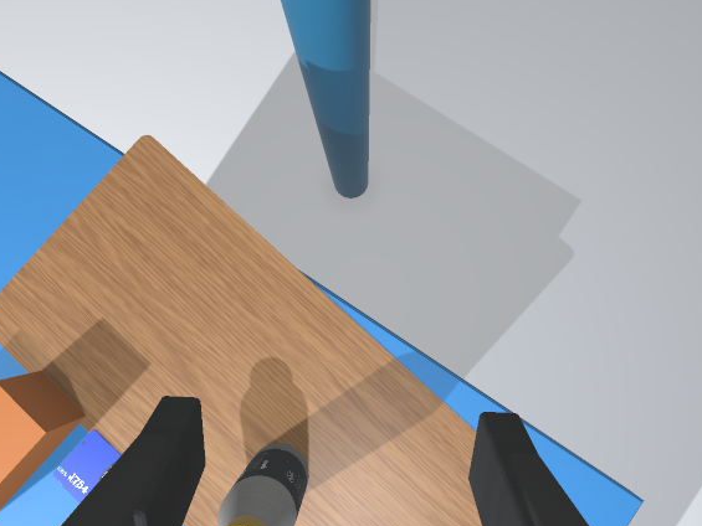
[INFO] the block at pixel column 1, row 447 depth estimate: 35.4 cm
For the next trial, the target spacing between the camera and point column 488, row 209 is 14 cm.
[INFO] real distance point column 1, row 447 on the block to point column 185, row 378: 13.9 cm
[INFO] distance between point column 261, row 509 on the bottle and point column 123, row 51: 135.9 cm
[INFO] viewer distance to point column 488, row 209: 123.4 cm
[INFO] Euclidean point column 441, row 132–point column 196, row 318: 99.9 cm
